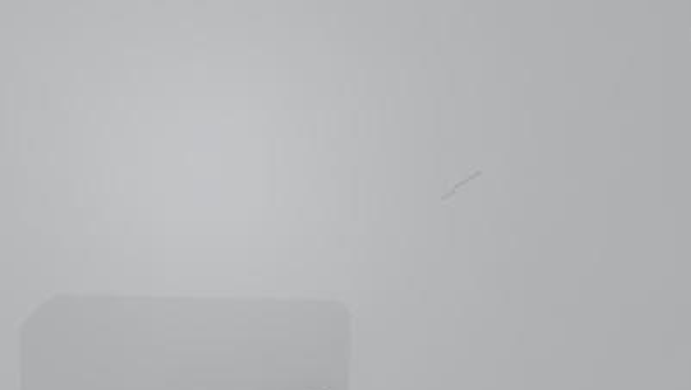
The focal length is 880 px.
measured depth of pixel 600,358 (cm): 22
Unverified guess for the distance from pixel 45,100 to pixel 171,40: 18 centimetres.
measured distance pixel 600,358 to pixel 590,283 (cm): 2
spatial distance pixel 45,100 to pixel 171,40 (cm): 3
